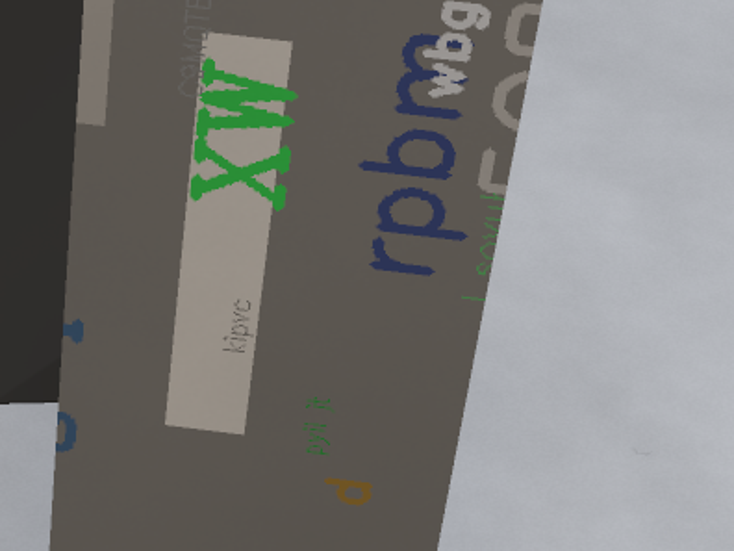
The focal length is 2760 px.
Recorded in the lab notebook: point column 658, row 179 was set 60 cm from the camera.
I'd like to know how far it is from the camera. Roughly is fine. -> 60 cm
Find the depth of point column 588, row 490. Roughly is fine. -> 52 cm
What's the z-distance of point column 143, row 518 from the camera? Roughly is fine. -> 34 cm
